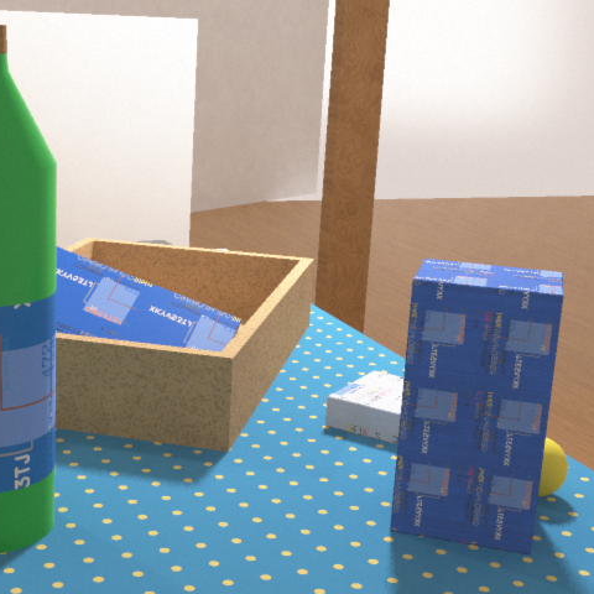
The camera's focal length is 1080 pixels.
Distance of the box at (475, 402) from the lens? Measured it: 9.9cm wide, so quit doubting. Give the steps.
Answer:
Real size ≈ 9.9 cm (given)
Endpoints: (403, 398), (547, 413)
Apparent size = sqrt((547 - 403)^2 + (413 - 398)^2) = 145 px
Distance = focal length * real size / apparent size = 1080 * 9.9 / 145 = 73.7 cm
